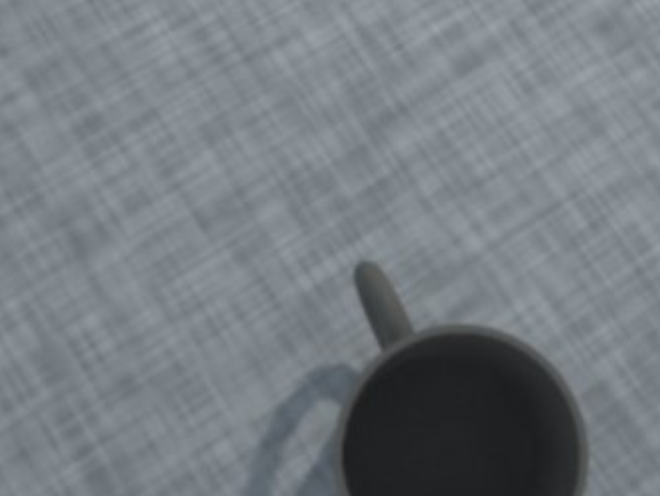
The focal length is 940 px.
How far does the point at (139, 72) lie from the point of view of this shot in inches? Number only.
17.4

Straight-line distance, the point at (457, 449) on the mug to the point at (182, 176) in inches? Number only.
6.7

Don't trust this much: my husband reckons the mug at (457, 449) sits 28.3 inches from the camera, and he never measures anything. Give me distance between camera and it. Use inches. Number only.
15.7

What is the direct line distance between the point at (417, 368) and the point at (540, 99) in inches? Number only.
5.5

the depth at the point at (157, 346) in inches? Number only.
16.3

